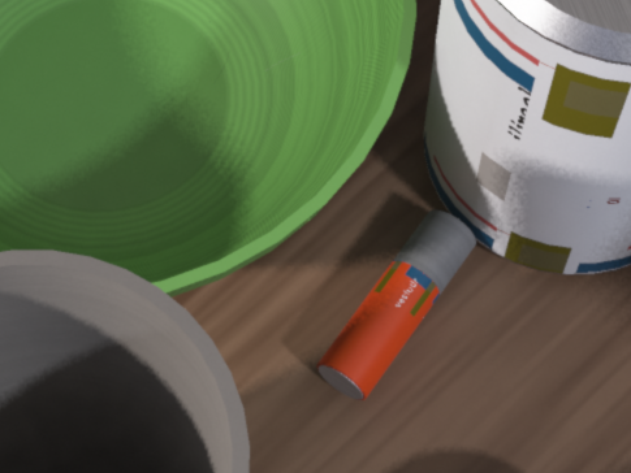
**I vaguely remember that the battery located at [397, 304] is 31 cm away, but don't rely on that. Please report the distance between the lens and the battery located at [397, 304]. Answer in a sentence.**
The battery located at [397, 304] has a depth from the camera of 39 cm.

